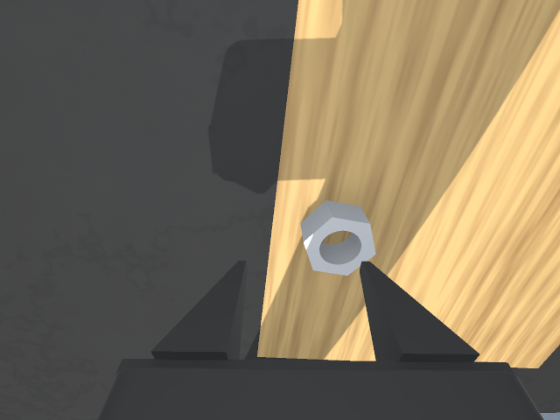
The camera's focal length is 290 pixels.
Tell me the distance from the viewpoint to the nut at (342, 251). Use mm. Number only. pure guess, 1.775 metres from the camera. 183
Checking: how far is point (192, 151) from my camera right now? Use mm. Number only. 158
